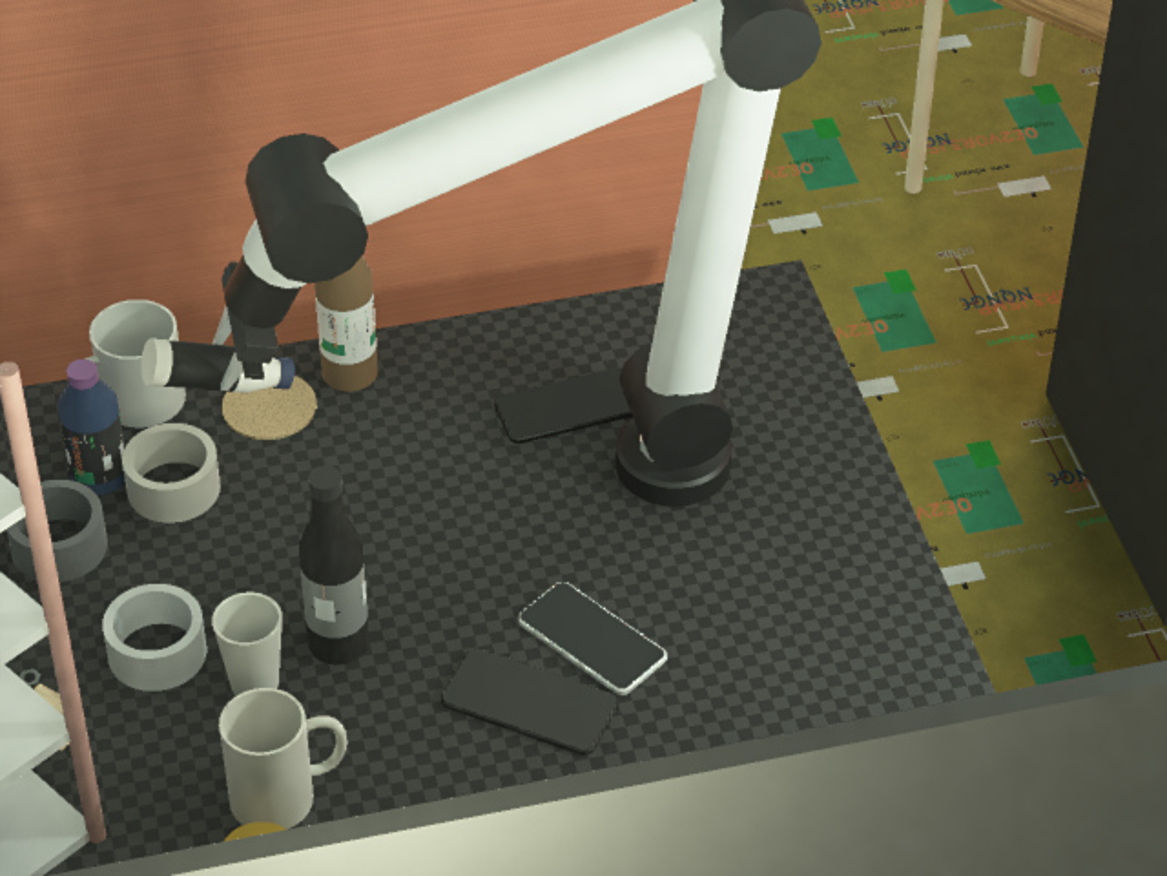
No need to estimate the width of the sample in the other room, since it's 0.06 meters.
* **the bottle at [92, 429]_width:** 0.06 meters
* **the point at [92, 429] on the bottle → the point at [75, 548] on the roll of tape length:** 0.12 meters
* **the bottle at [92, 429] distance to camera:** 2.84 meters
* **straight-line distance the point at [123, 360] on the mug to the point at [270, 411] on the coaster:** 0.17 meters
